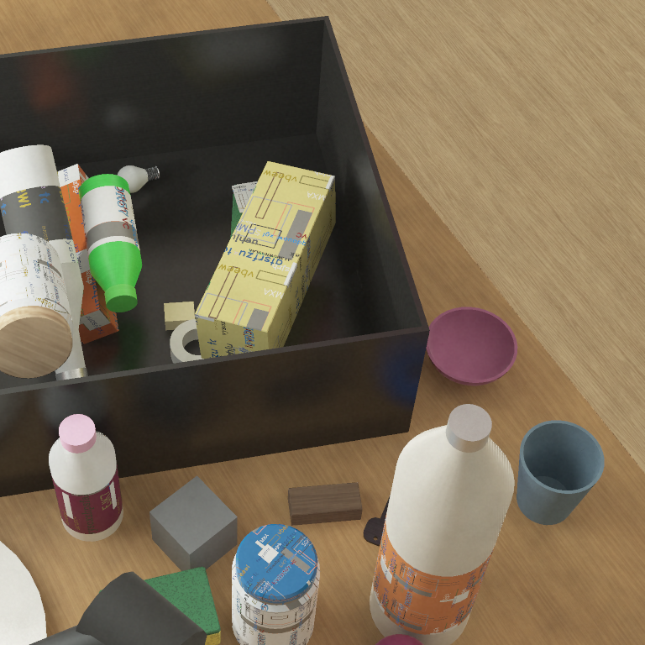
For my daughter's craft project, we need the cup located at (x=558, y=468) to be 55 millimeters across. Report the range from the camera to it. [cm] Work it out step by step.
Physical size ≈ 9.4 cm
Endpoints: (519, 507), (584, 429)
Apparent size = √((584 - 519)² + (507 - 429)²) = 102 px
Focal length ≈ 1340 px
Distance from the camera = focal length × physical size / apparent size = 1340 × 9.4 / 102 = 123.5 cm
